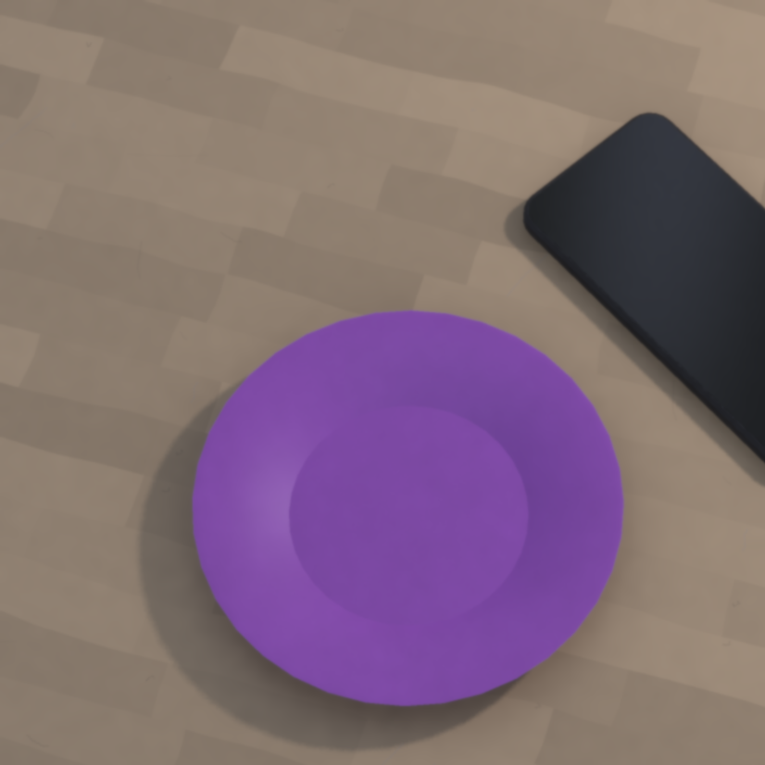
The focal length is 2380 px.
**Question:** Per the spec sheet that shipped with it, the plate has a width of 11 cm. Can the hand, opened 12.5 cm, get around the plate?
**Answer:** Yes.

